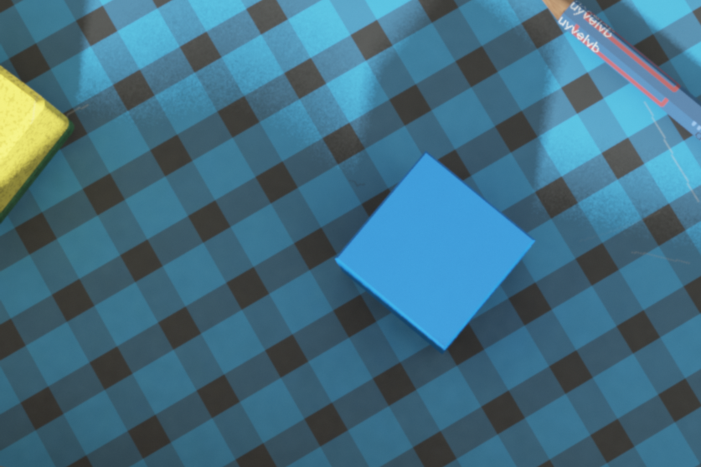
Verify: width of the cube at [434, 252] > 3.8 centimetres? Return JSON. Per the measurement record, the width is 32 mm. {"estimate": false}
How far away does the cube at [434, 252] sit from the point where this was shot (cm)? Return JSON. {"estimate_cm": 31.7}
